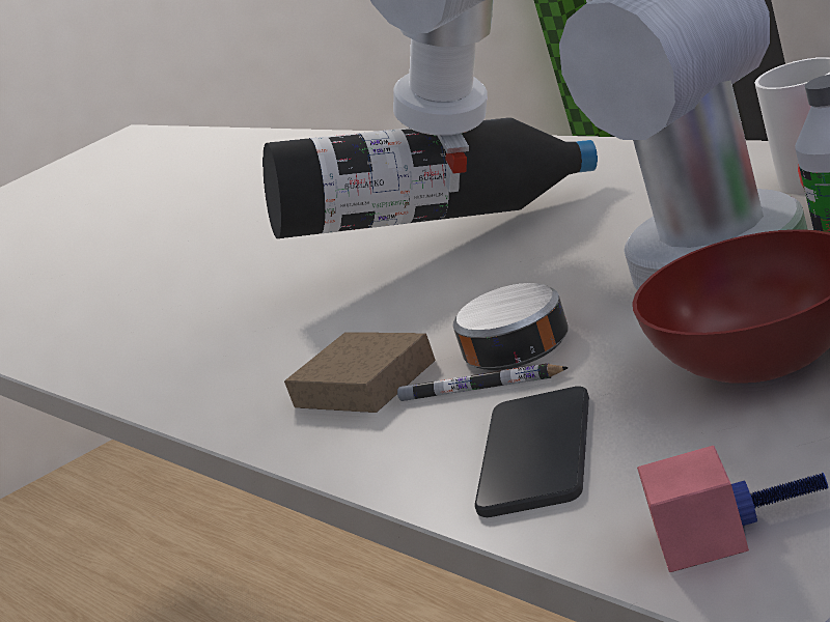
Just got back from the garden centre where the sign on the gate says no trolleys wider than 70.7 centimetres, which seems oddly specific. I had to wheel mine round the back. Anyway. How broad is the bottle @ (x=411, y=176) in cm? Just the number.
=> 7.9
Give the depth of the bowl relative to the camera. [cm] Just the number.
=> 104.8
